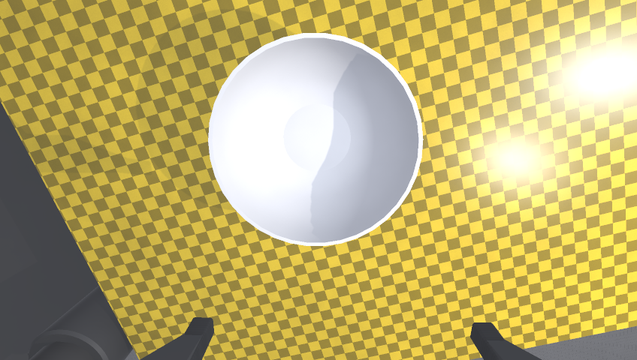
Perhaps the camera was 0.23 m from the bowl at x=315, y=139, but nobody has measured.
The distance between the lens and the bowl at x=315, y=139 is 0.275 m.
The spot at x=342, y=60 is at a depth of 0.228 m.
